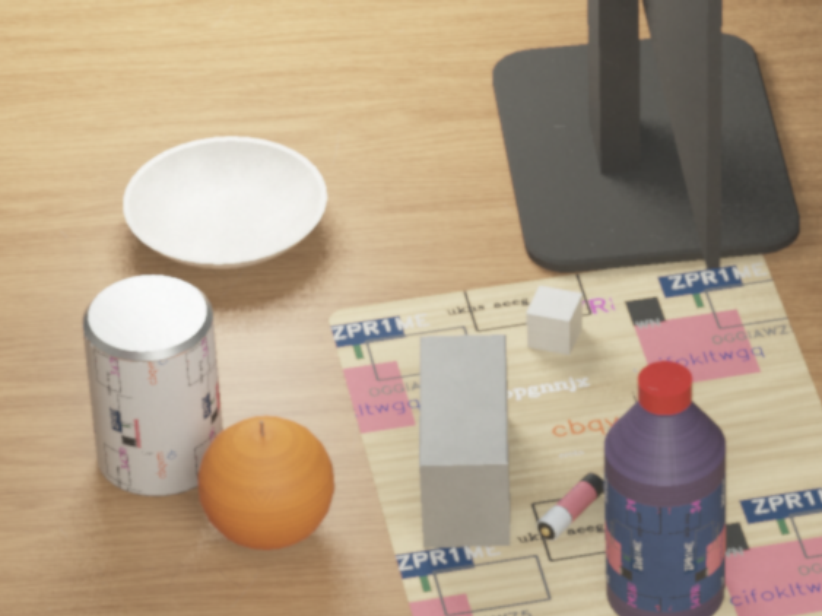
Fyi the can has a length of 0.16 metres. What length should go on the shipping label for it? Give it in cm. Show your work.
True size ≈ 16.0 cm (given)
No estimate is needed, so the answer is 16.0 cm.
